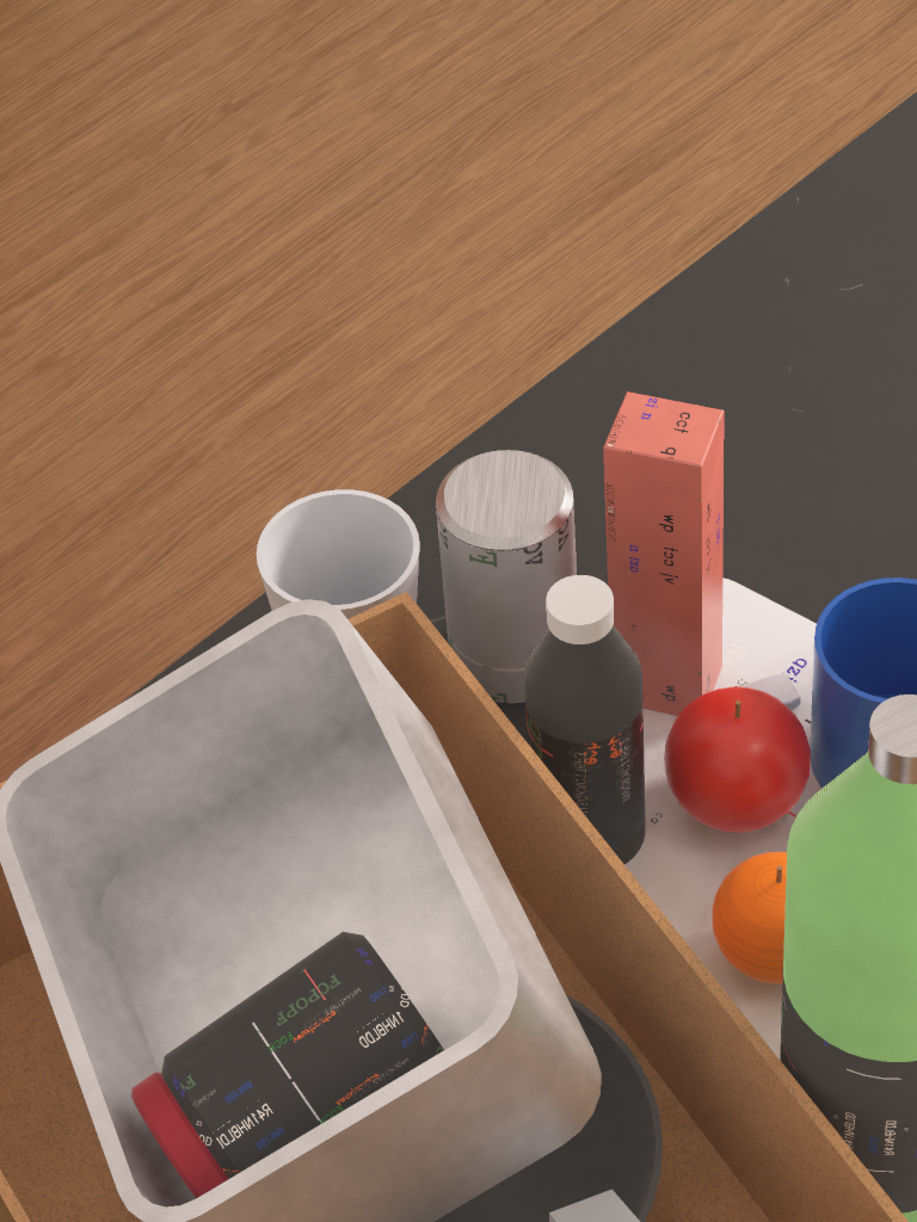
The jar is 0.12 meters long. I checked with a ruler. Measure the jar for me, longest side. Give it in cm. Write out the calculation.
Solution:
Actual size = 12.0 cm (as stated)
There's nothing to calculate: the length is 12.0 cm.
